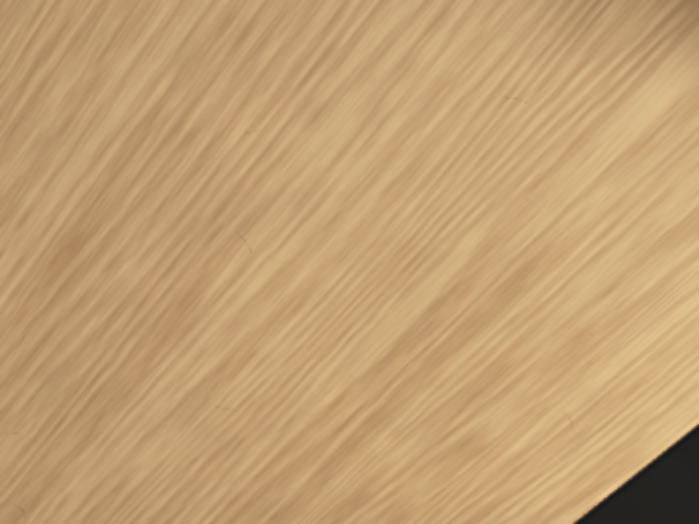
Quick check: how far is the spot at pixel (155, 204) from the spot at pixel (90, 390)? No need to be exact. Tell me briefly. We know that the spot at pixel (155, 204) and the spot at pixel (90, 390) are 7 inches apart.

Straight line: 7 inches.

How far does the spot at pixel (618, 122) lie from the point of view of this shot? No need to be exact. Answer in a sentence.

The depth is 28 inches.

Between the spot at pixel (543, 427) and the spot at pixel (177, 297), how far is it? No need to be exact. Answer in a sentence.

It comes to 13 inches.

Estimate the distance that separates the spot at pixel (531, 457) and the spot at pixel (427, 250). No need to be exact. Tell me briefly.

10 inches

